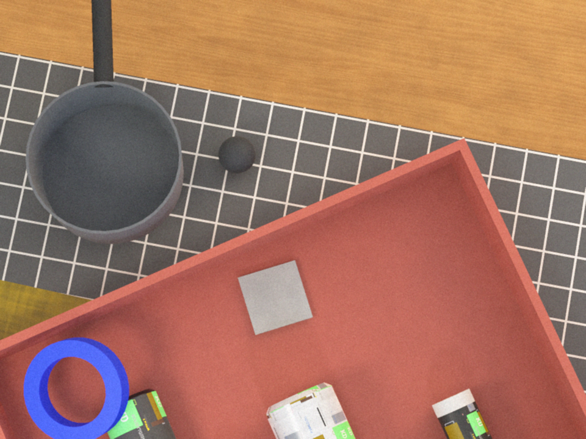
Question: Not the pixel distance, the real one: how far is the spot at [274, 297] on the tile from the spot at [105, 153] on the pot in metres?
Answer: 0.26 meters

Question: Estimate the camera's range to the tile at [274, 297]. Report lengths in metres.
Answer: 1.7 meters

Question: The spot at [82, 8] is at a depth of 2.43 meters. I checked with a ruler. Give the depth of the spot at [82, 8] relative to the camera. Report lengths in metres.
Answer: 2.43 meters

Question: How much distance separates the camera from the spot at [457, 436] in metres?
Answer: 1.58 meters

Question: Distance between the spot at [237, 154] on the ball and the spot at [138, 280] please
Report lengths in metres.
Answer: 0.18 meters

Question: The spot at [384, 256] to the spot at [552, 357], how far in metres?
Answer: 0.21 meters

